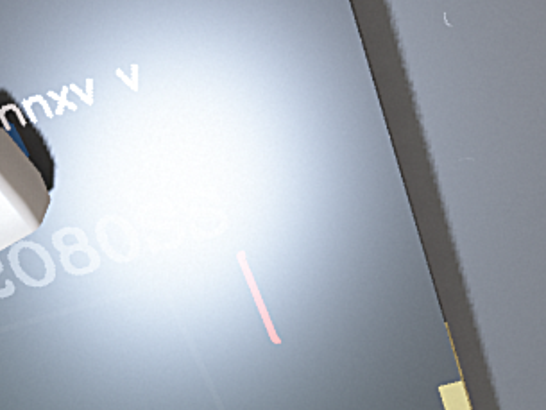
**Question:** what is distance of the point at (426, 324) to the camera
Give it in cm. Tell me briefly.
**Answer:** Its depth is about 23.9cm.

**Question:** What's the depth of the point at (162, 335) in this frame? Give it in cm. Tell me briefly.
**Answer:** Close to 24.1cm.

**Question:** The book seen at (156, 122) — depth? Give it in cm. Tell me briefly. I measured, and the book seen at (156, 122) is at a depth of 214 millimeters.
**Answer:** 21.4cm.

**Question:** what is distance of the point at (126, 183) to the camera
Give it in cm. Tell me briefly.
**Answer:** The camera is 22.1cm from the point at (126, 183).

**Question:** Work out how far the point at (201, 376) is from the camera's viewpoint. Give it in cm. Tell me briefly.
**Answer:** 24.7cm.

